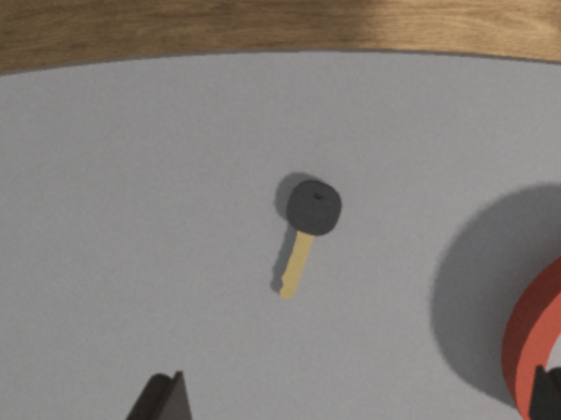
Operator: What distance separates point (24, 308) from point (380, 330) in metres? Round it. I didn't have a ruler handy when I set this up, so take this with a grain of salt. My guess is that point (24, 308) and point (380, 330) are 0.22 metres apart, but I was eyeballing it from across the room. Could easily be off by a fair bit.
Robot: 0.17
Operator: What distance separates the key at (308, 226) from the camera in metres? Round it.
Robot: 0.21
